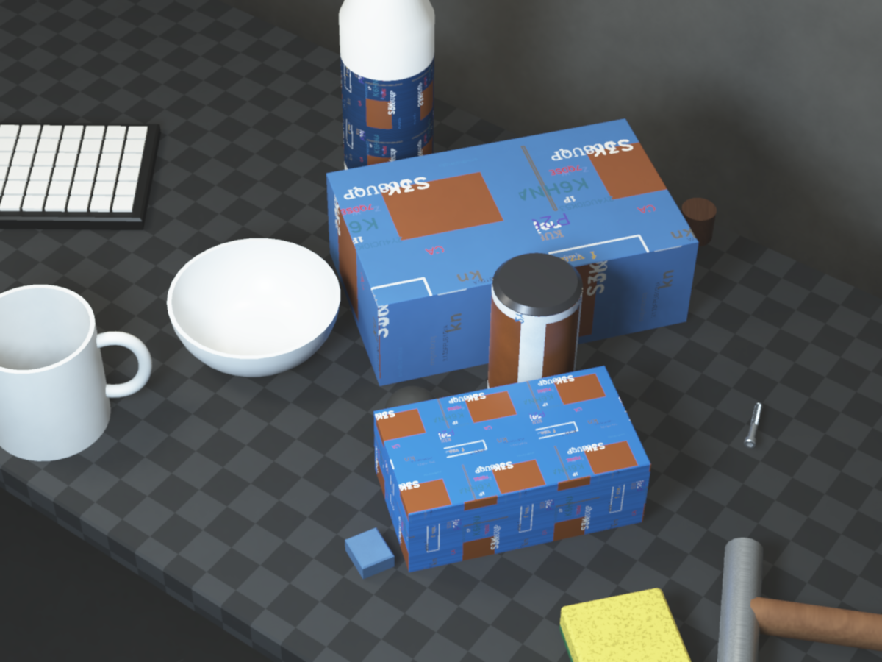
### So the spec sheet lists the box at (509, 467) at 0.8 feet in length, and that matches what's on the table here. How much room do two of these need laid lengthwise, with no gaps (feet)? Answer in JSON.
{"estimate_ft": 1.6}

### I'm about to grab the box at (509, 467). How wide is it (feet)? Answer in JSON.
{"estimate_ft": 0.5}

